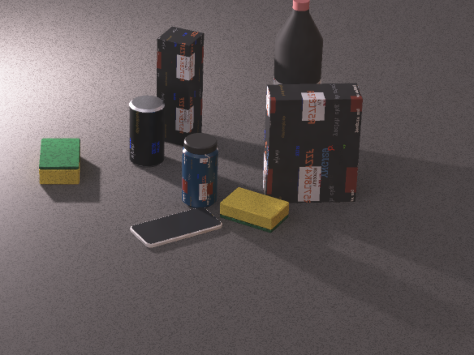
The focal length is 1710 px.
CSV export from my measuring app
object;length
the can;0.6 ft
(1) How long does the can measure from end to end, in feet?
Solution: 0.6
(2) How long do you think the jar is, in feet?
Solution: 0.6
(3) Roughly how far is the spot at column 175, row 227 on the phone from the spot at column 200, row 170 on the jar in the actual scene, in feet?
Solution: 0.5
